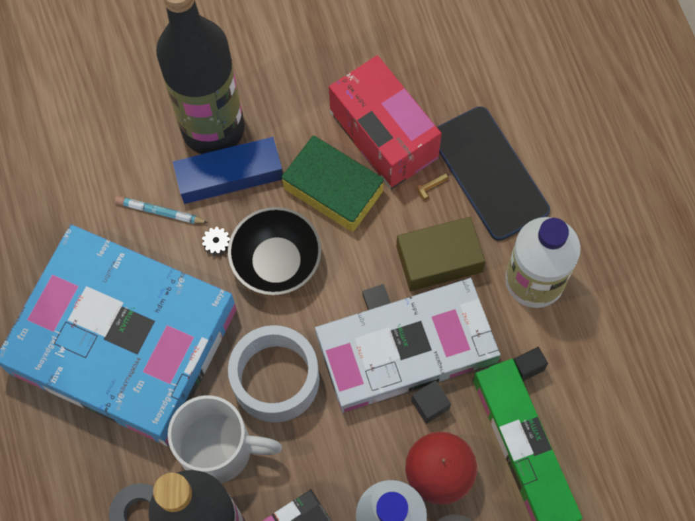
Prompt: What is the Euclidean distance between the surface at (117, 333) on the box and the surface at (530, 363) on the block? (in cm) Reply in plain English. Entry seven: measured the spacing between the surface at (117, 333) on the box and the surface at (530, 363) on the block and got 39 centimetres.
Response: The stated value is 39 centimetres.

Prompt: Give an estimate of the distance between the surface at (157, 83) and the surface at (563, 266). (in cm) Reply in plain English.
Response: I get 48 centimetres.

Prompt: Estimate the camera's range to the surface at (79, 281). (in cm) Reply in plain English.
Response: That's 119 centimetres.

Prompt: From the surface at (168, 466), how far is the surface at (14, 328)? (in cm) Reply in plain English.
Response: I get 20 centimetres.

